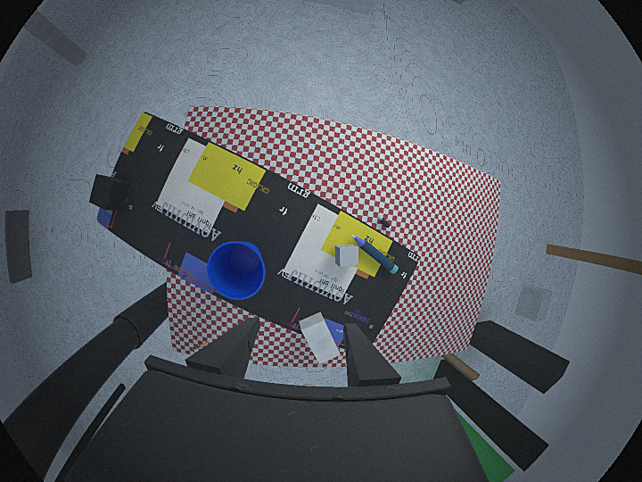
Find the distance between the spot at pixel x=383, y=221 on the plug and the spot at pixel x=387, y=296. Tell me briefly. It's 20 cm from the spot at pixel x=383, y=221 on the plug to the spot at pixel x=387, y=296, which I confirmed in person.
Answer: 20 cm
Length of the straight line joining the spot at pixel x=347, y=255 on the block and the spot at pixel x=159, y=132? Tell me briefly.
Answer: 55.1 cm
